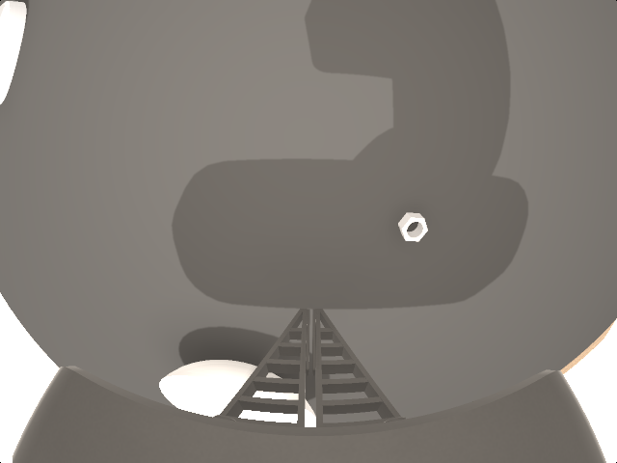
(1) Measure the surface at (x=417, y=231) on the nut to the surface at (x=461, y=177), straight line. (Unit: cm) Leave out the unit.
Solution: 2.8
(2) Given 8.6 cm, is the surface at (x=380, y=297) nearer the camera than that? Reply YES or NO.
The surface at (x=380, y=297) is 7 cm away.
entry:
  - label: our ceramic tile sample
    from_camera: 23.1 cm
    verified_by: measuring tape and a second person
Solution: YES
